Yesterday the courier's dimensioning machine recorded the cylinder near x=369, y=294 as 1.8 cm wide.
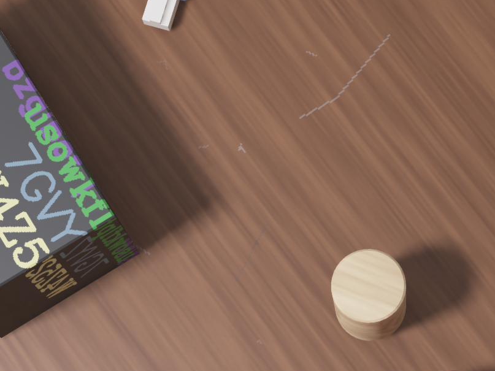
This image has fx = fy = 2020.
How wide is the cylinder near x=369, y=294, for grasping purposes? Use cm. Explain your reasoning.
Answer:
Real size = 1.8 cm (given)
Answer: 1.8 cm
